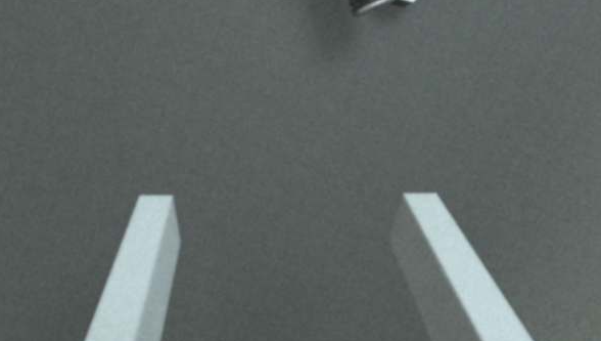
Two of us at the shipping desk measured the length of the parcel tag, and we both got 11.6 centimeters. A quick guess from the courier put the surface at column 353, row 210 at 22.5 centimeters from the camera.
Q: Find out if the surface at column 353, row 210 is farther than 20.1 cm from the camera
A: No.
